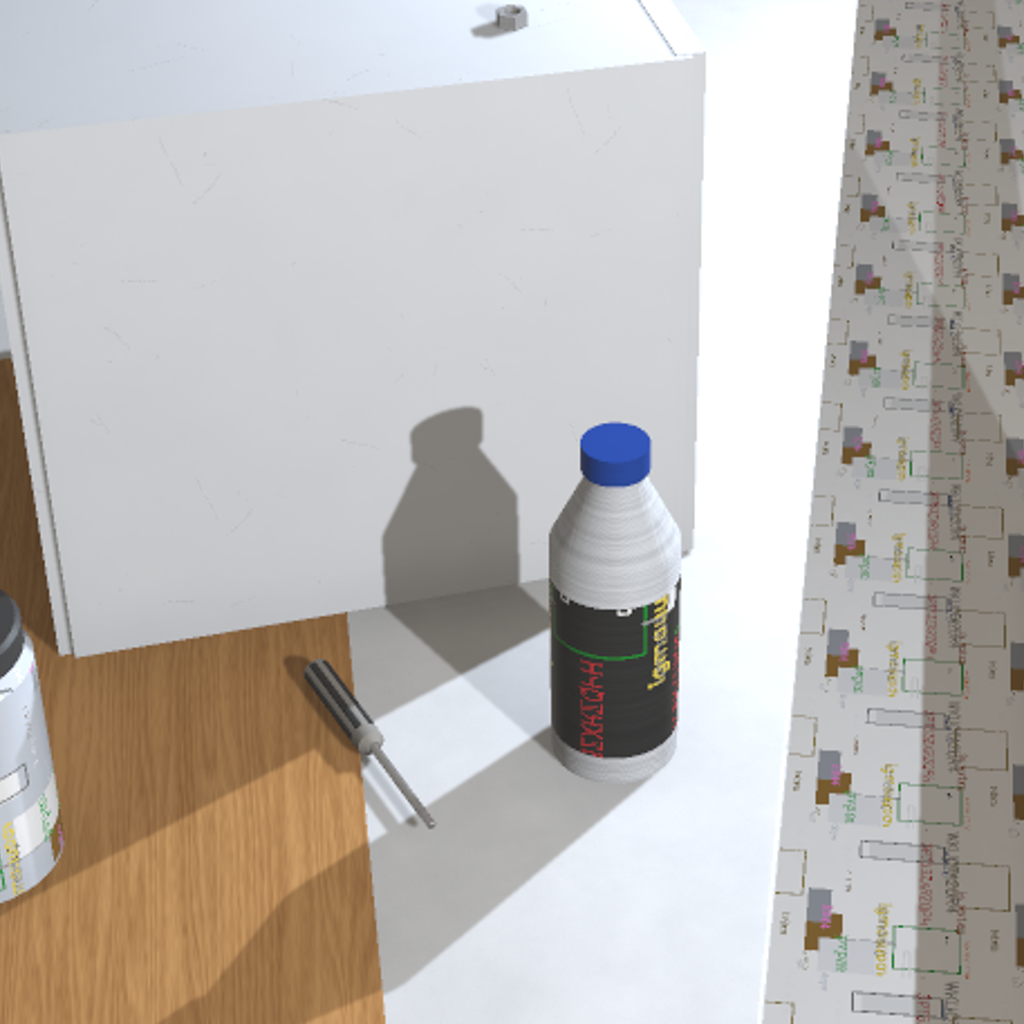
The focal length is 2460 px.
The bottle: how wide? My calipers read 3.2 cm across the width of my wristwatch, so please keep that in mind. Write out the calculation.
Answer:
Depth ≈ 107.3 cm
Edges: (550, 603), (680, 603)
Apparent size = 680 - 550 = 130 px
True size = depth × apparent size / focal length = 107.3 × 130 / 2460 = 5.7 cm
